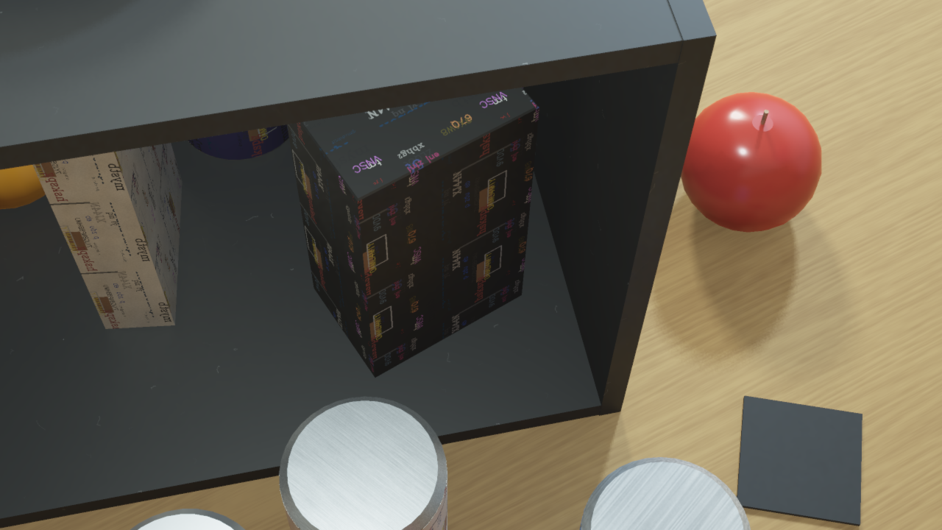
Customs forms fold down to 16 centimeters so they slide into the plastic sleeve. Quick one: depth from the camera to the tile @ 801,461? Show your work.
True size ≈ 6.4 cm
Edges: (739, 451), (861, 470)
Size in pixels = √((861 - 739)² + (470 - 451)²) = 123 px
Focal length ≈ 1360 px
Depth = focal length × true size / size in pixels = 1360 × 6.4 / 123 = 70.8 cm
